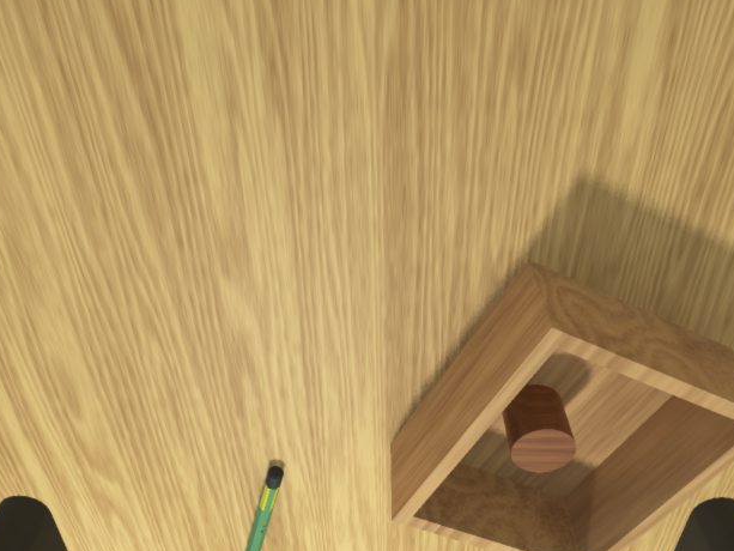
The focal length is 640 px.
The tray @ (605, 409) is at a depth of 291 mm.
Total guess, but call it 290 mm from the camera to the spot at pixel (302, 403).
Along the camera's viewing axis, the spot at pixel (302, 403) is 296 mm out.
